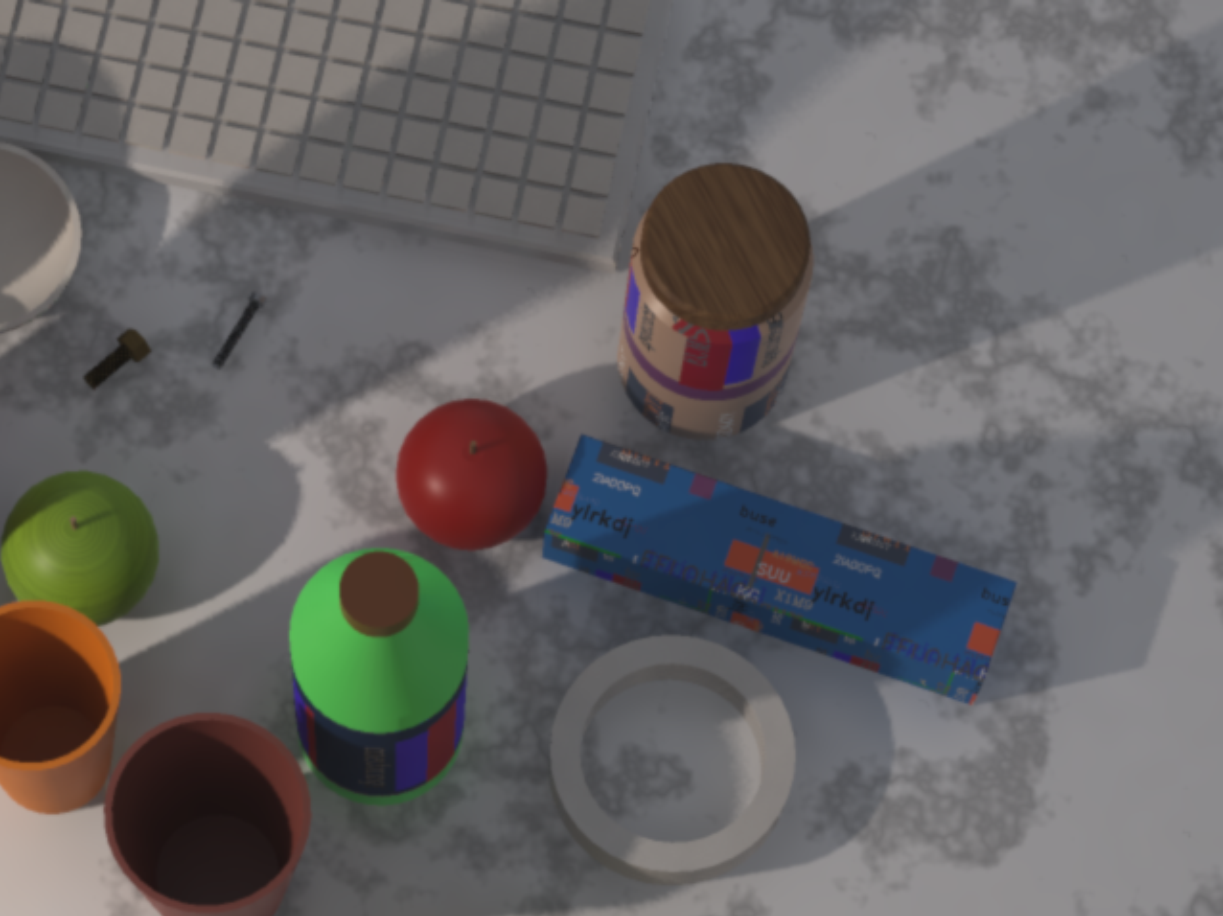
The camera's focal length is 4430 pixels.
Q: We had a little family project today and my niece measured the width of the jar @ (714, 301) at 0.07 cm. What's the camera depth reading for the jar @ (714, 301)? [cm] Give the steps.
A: 0.07 cm can't be right, so I'll go by the picture.
Physical span ≈ 7.0 cm
Edge pixels: (628, 289), (803, 314)
Span in pixels = √((803 − 628)² + (314 − 289)²) = 177 px
Depth = focal length × physical span / span in pixels = 4430 × 7.0 / 177 = 175.2 cm
